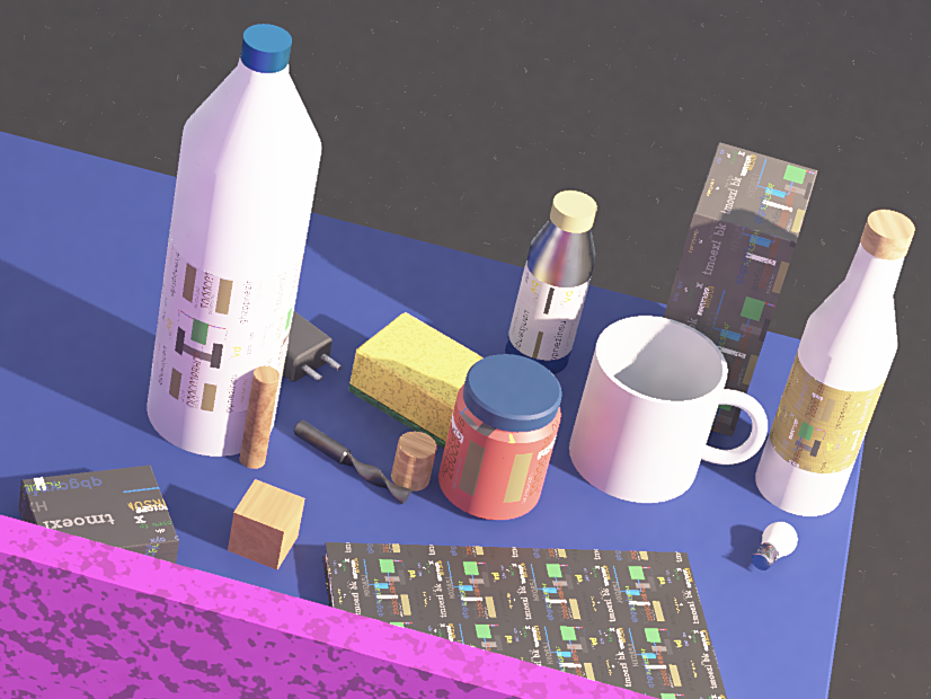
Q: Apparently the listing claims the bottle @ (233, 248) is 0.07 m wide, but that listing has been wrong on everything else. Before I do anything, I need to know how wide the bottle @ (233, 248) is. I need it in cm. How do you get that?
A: Depth ≈ 175.1 cm
Endpoints: (171, 230), (304, 249)
Span in pixels = √((304 − 171)² + (249 − 230)²) = 134 px
Focal length ≈ 2740 px
Real span = depth × span in pixels ÷ focal length = 175.1 × 134 ÷ 2740 = 8.6 cm
